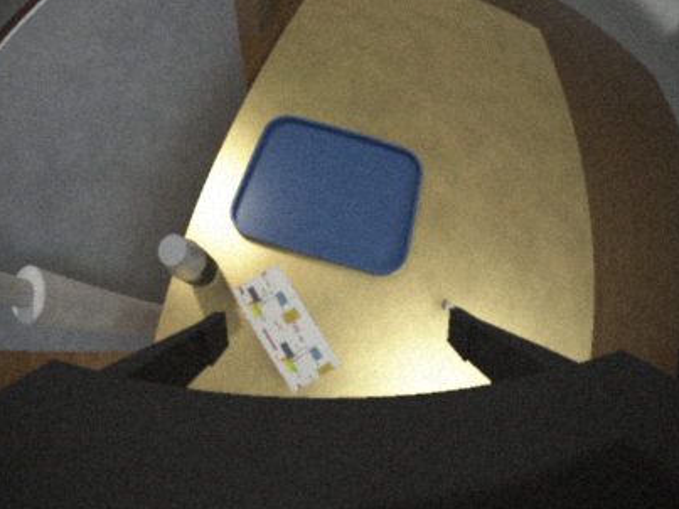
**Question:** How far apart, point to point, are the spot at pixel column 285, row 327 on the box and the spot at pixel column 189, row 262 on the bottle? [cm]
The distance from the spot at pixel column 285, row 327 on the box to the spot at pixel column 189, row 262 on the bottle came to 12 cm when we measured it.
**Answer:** 12 cm

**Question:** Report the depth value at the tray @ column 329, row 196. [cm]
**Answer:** roughly 40.5 cm

